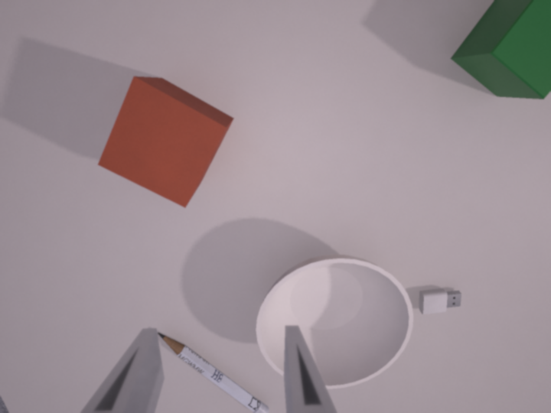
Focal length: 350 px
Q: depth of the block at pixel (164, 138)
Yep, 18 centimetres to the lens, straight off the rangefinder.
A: 18 centimetres
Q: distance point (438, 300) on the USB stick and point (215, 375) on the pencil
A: 19 centimetres
